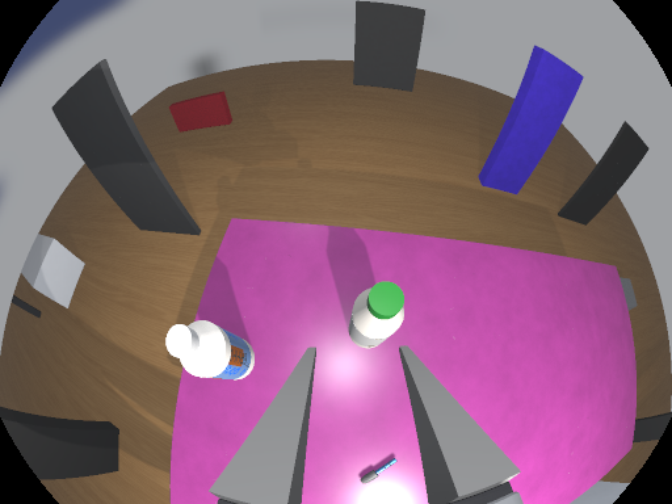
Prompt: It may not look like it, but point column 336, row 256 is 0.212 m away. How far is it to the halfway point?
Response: 0.106 m

